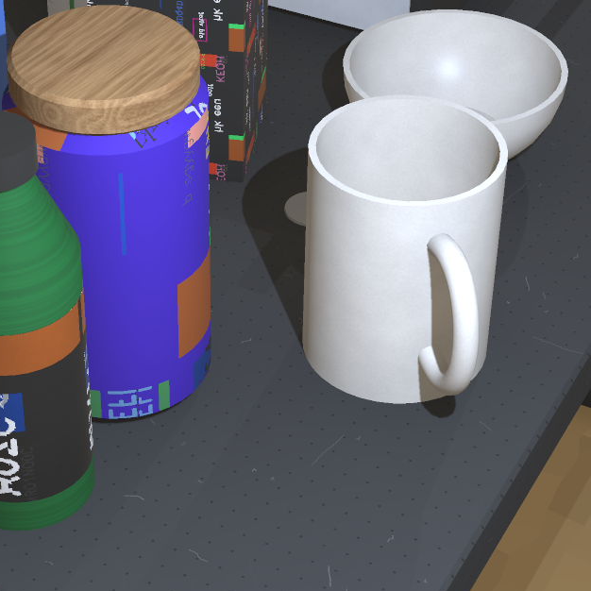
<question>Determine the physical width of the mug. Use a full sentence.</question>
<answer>Edge to edge, the mug spans 7.5 centimetres.</answer>
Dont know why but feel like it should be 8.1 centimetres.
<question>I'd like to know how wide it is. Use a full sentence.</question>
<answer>The true width of the mug is 7.5 centimetres.</answer>
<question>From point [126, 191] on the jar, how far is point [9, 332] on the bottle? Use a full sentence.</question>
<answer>The segment joining point [126, 191] on the jar and point [9, 332] on the bottle has a length of 7.2 centimetres.</answer>
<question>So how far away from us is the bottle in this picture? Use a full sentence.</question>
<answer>The bottle sits 65.3 centimetres from the camera.</answer>
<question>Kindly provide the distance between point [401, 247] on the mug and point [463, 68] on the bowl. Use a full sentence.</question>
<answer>Measured point to point, point [401, 247] on the mug and point [463, 68] on the bowl are 24 centimetres apart.</answer>
